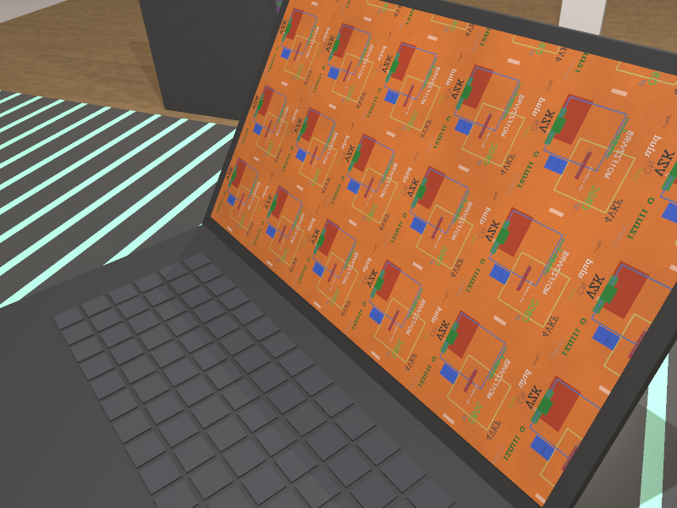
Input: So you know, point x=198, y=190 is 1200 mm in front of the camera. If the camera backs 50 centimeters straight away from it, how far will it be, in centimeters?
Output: 170 centimeters
